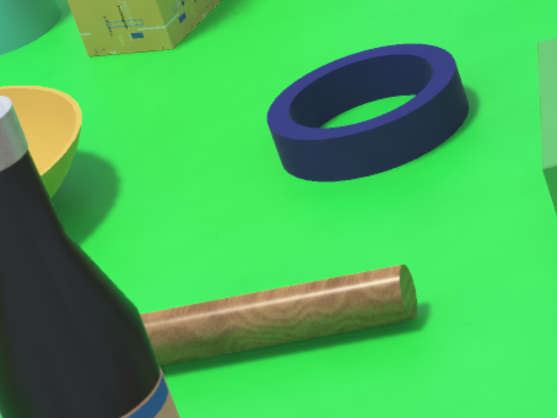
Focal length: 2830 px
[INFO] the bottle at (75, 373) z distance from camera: 992mm
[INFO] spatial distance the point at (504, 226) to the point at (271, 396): 148mm
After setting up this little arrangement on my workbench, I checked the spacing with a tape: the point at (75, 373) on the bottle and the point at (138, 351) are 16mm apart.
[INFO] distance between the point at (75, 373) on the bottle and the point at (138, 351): 16mm
